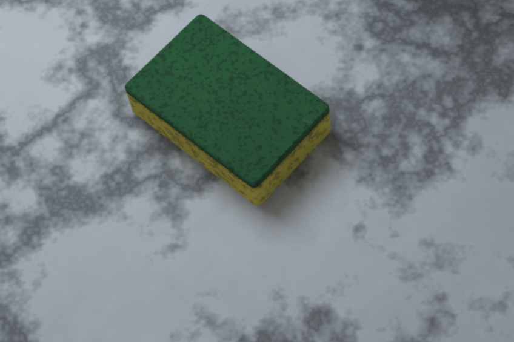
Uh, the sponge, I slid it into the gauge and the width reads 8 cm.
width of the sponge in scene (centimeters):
8
